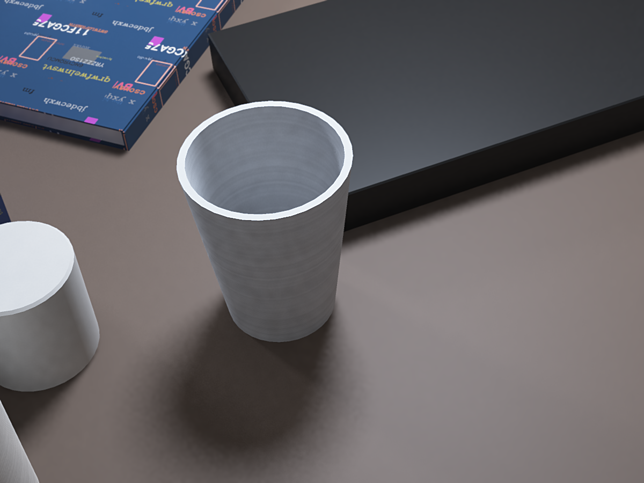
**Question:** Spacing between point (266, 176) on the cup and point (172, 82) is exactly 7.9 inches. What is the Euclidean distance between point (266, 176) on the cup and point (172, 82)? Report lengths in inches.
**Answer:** 7.9 inches.

